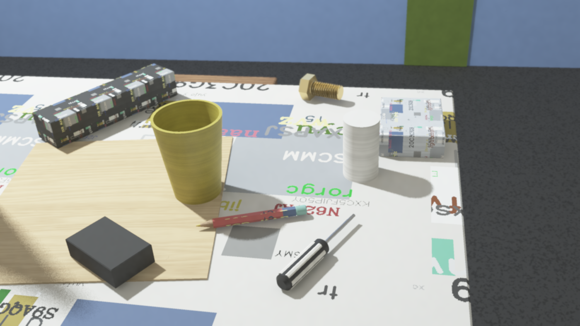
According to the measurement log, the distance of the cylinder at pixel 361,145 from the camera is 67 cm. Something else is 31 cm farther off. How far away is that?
98 cm.
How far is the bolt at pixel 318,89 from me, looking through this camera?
About 85 cm.
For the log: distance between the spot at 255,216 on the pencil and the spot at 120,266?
About 14 cm.
